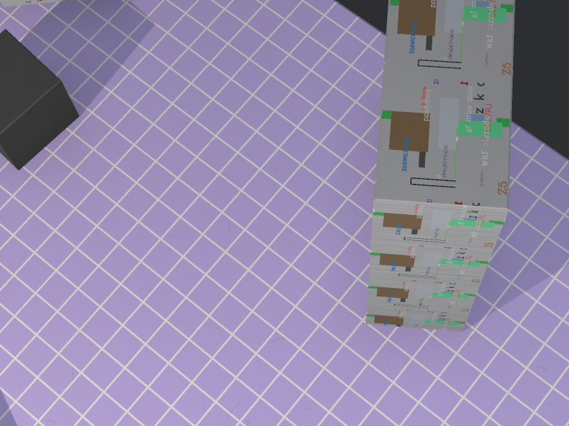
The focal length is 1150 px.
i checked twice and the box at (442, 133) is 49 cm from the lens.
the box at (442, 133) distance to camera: 49 cm
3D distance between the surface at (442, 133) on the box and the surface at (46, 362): 30 cm
